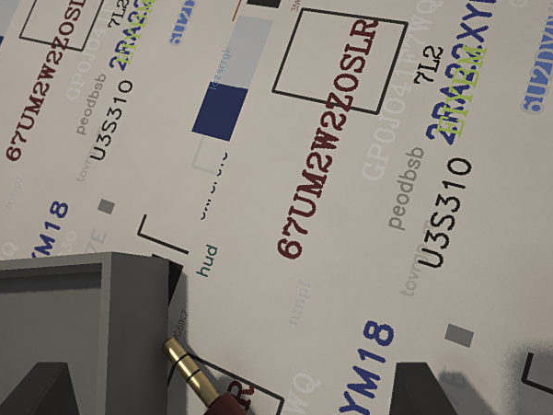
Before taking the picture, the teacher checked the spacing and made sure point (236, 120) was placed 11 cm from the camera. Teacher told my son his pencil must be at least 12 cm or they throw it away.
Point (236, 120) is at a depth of 11 cm.
